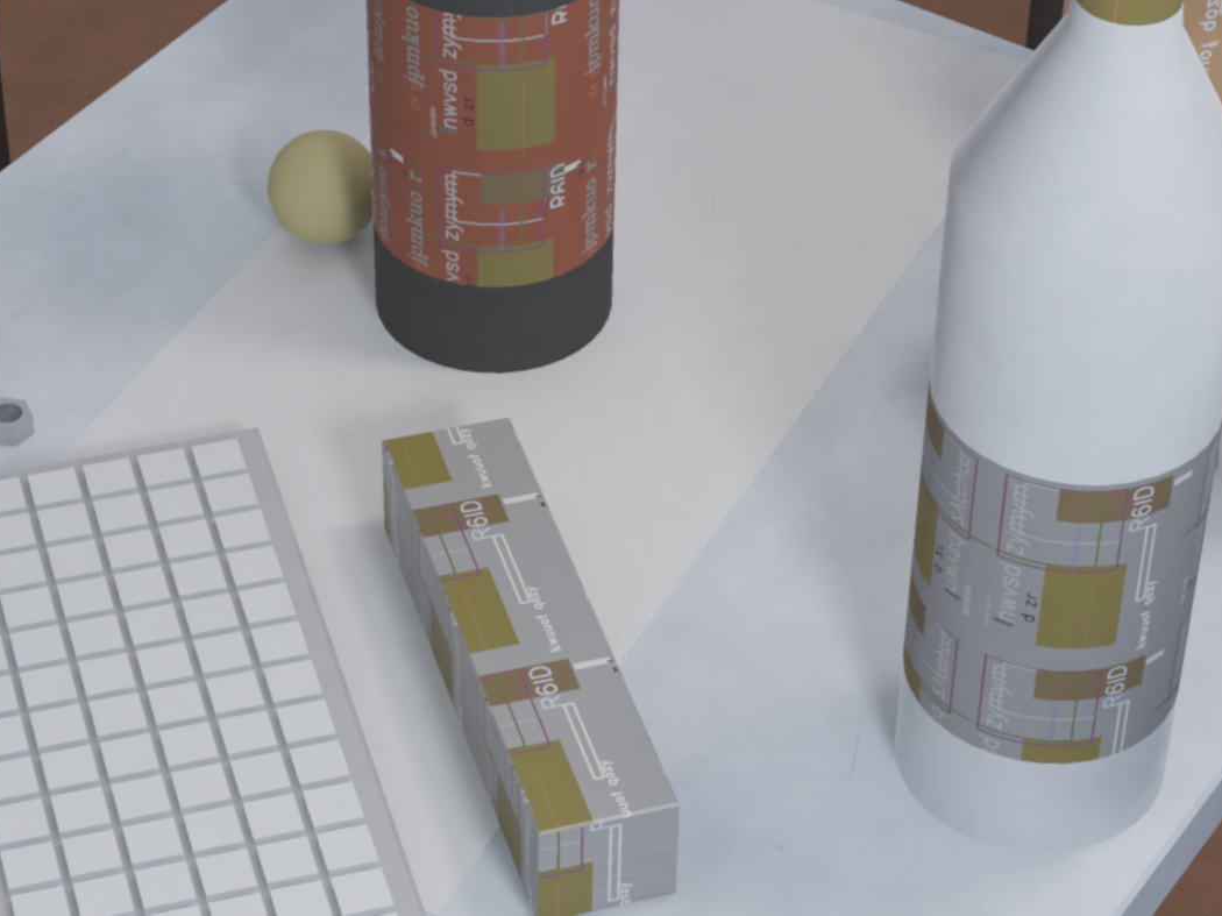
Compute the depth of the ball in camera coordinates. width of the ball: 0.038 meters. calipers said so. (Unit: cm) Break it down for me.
Actual size = 3.8 cm, as given
Edge pixels: (268, 186), (370, 186)
Apparent size = 370 − 268 = 102 px
Focal length ≈ 3720 px
Depth = focal length × actual size ÷ apparent size = 3720 × 3.8 ÷ 102 = 138.6 cm
